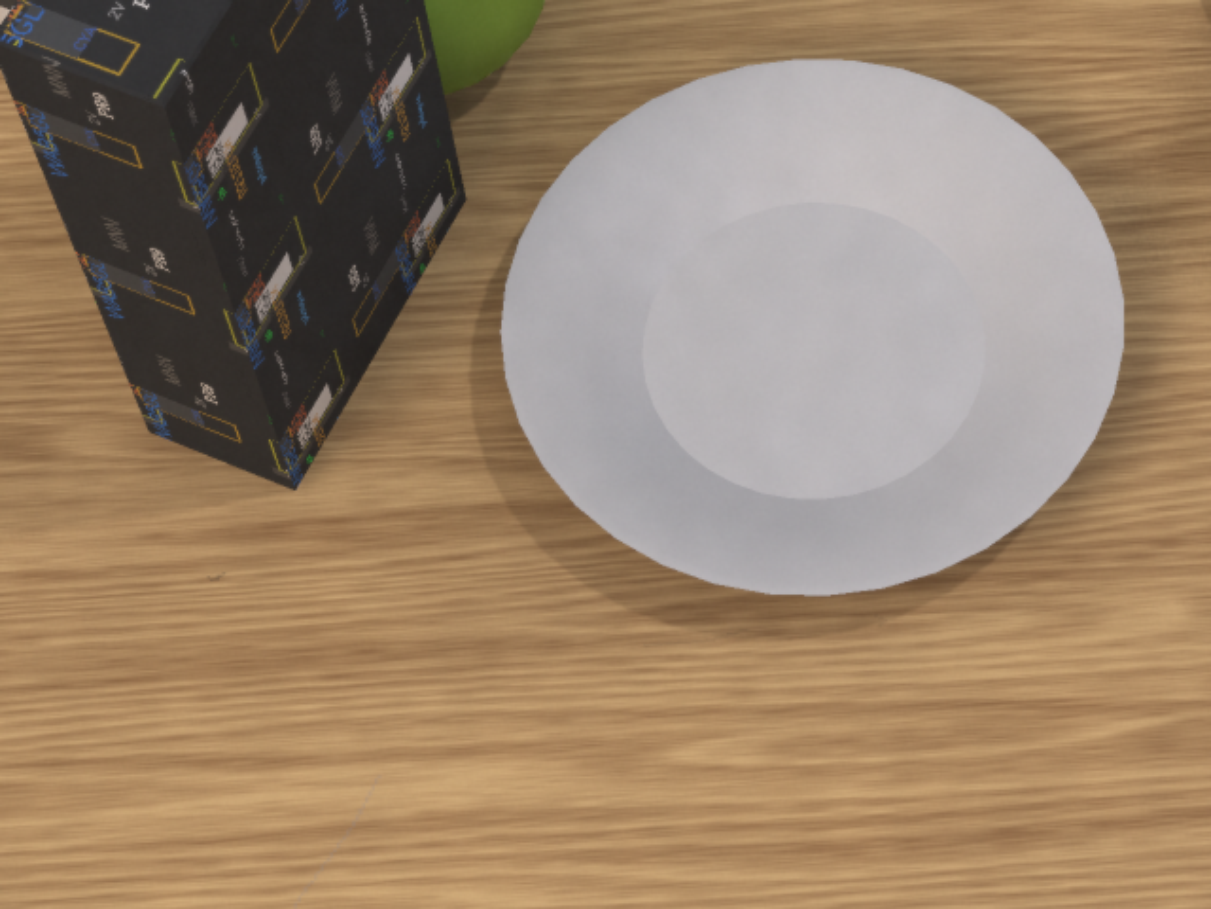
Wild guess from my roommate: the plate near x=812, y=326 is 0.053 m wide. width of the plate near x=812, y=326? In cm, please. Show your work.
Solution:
Depth ≈ 80.4 cm
Opposite edges: (502, 327), (1123, 327)
Size in pixels = 1123 − 502 = 621 px
Focal length ≈ 3390 px
Real size = depth × size in pixels / focal length = 80.4 × 621 / 3390 = 14.7 cm
